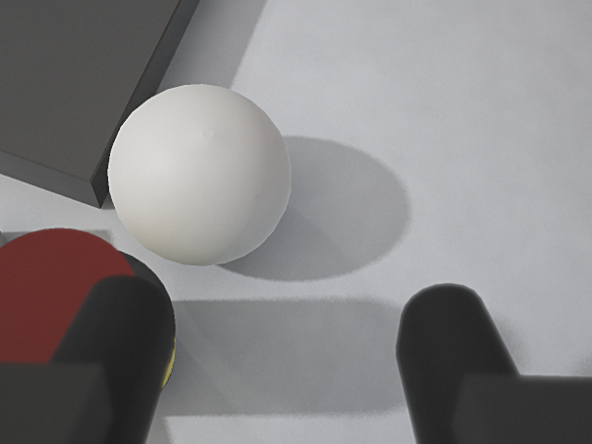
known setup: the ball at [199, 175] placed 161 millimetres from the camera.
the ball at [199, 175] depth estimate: 161 millimetres
